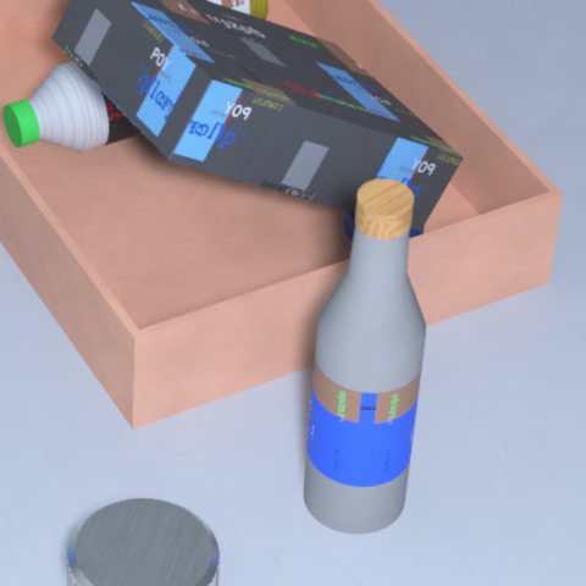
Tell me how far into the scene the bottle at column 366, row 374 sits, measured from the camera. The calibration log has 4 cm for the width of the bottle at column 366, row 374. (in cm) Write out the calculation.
Real size = 4.0 cm (as stated)
Opposite edges: (315, 351), (422, 361)
Size in pixels = √((422 - 315)² + (361 - 351)²) = 107 px
Focal length ≈ 2610 px
Depth = focal length · real size / size in pixels = 2610 · 4.0 / 107 = 97.6 cm
